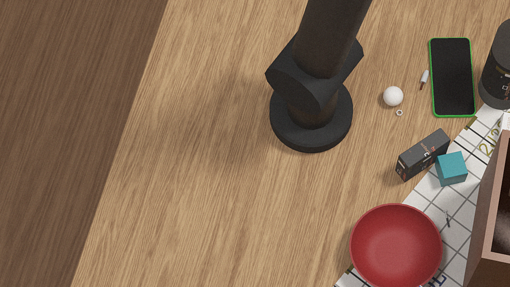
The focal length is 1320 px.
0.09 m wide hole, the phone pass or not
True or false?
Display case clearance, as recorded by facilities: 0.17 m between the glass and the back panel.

true

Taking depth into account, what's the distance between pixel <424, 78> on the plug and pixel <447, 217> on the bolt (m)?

0.24 m

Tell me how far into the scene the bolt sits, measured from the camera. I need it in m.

2.1 m

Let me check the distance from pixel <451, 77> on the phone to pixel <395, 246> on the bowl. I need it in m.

0.31 m

